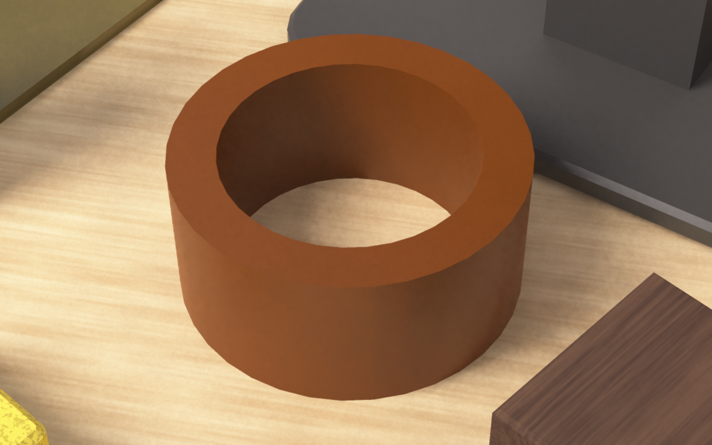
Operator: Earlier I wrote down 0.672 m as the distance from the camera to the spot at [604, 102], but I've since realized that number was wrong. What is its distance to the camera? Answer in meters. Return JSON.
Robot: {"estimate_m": 0.502}
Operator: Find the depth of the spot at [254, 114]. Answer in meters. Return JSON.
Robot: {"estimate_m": 0.455}
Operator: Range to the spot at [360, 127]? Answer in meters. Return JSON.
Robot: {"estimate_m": 0.477}
